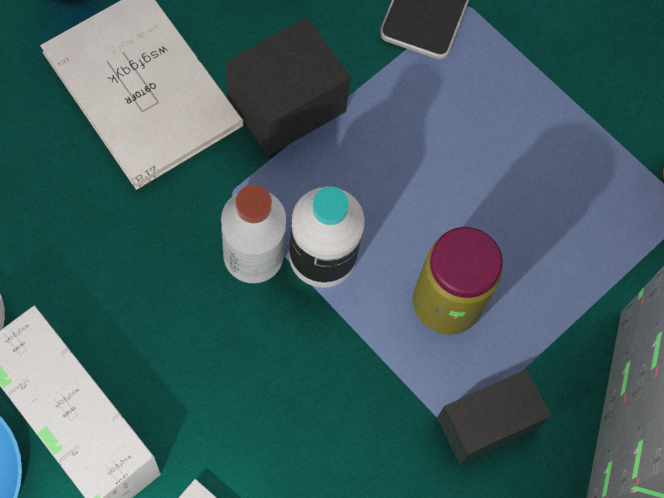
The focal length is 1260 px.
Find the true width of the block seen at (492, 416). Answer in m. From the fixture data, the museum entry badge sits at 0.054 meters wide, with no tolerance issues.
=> About 0.049 meters
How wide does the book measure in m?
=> About 0.123 meters
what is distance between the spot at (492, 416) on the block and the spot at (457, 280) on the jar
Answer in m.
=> About 0.127 meters
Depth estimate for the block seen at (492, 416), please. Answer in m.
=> About 1.074 meters
